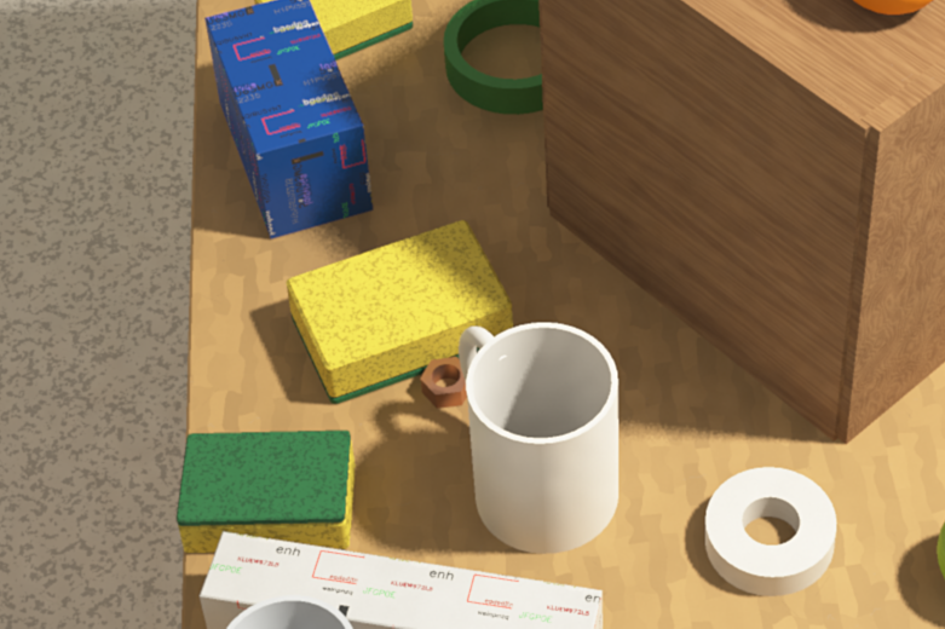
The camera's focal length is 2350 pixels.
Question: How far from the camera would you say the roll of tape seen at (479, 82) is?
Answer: roughly 1.51 m

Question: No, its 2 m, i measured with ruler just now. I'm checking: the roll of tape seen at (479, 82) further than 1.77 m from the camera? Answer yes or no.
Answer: yes

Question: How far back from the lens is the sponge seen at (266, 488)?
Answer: roughly 1.7 m

